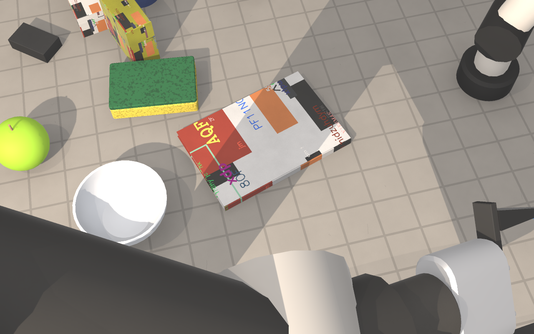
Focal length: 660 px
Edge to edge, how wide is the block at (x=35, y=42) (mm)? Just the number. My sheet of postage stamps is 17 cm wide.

39

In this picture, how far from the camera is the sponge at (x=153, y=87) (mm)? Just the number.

830

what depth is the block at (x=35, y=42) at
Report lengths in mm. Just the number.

880

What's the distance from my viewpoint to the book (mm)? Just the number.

807

